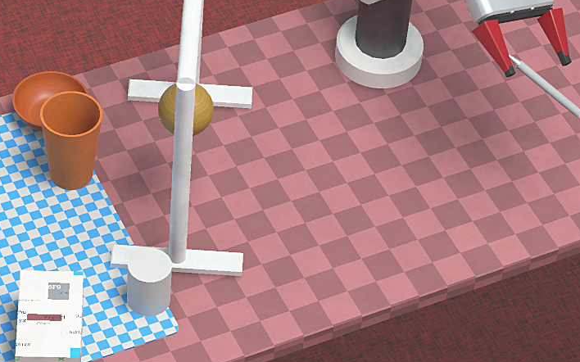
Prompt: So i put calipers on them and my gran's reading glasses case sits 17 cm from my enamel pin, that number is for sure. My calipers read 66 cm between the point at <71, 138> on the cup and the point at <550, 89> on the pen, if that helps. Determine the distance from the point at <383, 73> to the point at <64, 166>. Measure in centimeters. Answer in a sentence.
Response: It comes to 51 cm.

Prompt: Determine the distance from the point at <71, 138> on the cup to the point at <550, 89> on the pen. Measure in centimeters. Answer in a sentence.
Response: The stated value is 66 cm.

